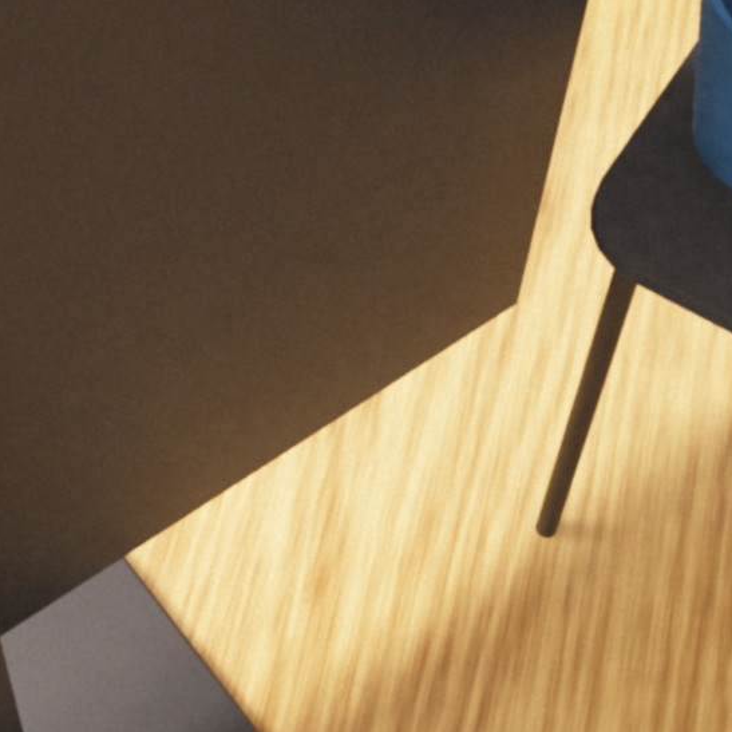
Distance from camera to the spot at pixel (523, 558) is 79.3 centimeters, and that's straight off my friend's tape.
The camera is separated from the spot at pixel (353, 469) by 81.1 centimeters.
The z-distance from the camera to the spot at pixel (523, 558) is 79.3 centimeters.
